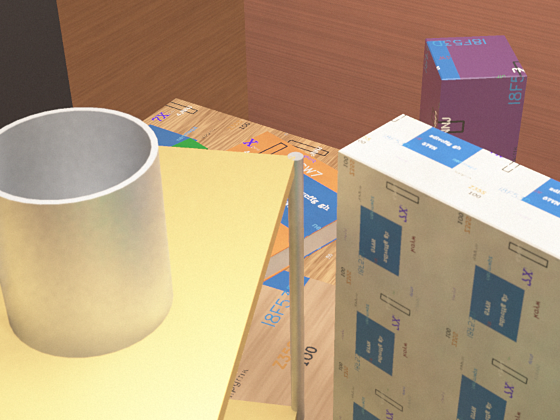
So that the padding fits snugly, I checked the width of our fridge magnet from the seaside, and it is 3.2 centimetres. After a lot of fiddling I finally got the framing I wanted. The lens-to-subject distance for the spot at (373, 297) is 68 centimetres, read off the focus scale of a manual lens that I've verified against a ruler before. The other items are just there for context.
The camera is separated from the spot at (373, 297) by 68 centimetres.
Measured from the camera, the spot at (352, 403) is 75.4 centimetres away.
